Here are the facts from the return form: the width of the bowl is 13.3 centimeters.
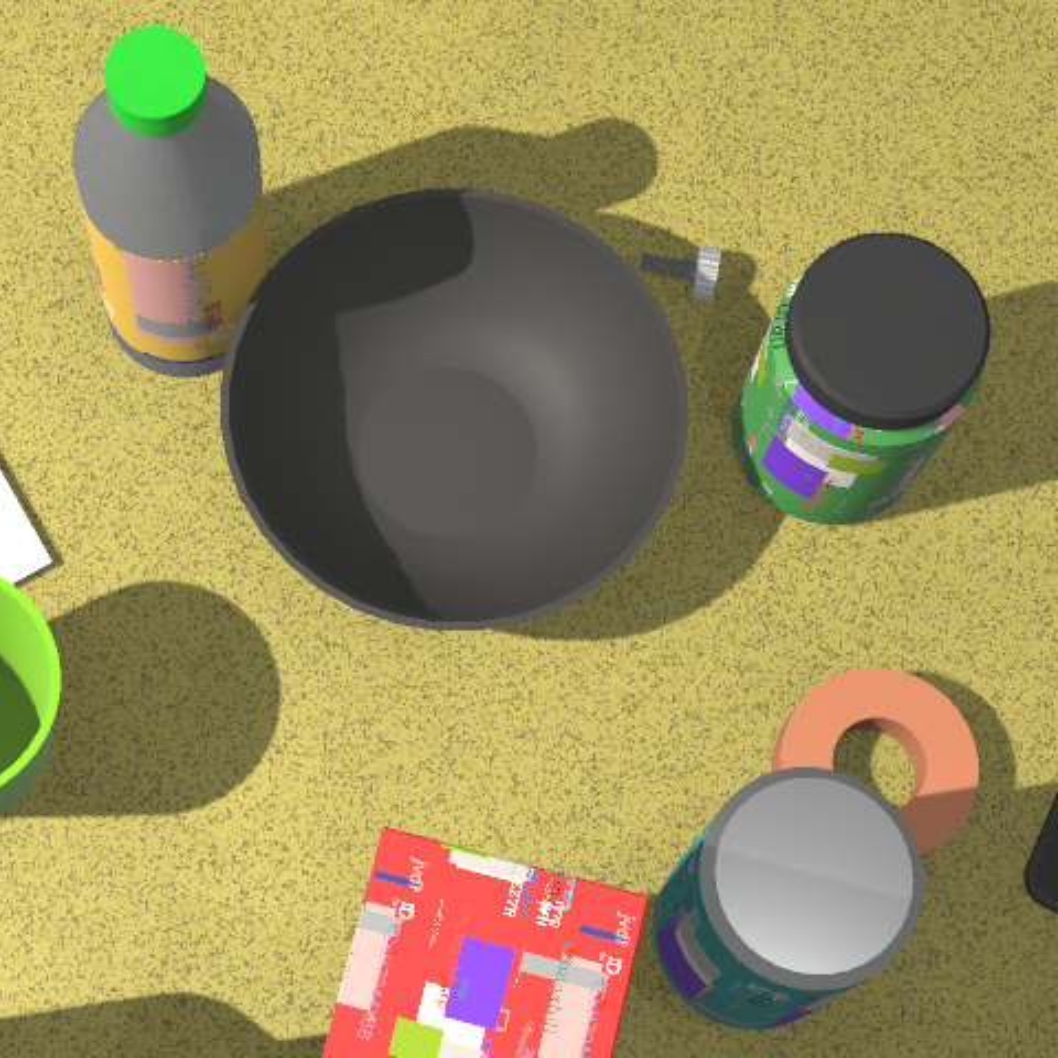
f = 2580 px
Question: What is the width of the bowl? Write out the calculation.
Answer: Real size = 13.3 cm (as stated)
No estimate is needed, so the answer is 13.3 cm.
